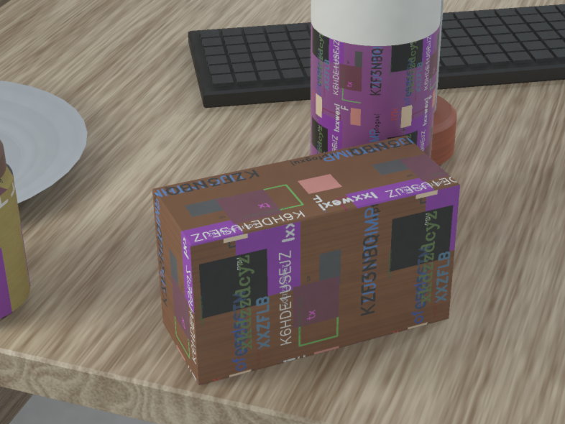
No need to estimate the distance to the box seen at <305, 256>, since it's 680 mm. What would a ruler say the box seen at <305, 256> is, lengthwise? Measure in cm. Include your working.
Depth ≈ 68.0 cm (your figure)
Endpoints: (160, 290), (456, 227)
Size in the image = √((456 − 160)² + (290 − 227)²) = 303 px
Focal length ≈ 1190 px
Actual size = depth × size in the image / focal length = 68.0 × 303 / 1190 = 17.3 cm
